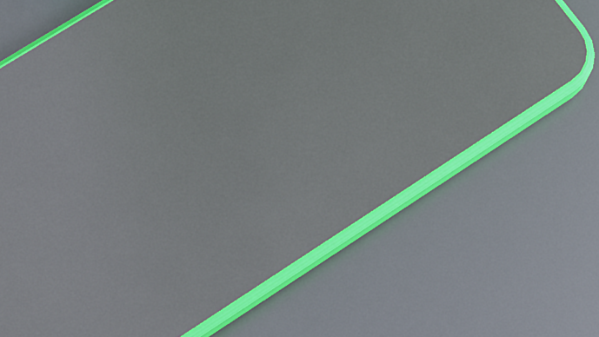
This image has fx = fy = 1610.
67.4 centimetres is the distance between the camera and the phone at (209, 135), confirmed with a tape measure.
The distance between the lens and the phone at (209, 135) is 67.4 centimetres.
